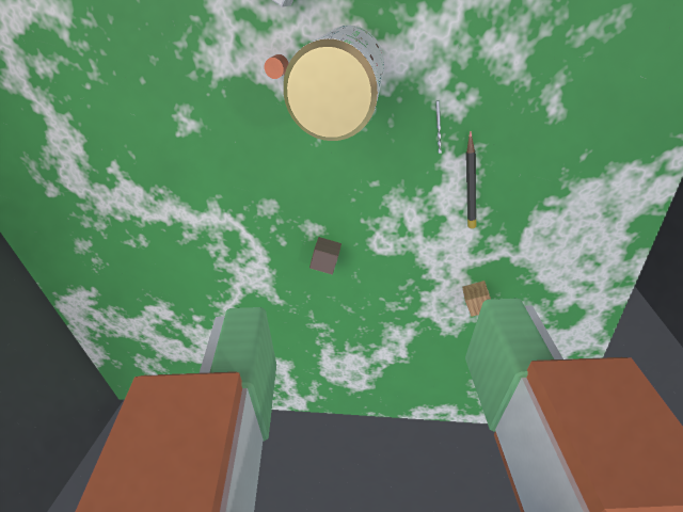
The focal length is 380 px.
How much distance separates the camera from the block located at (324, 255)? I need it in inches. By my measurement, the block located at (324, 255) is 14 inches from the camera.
14 inches

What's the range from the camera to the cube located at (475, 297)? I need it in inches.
14.3 inches

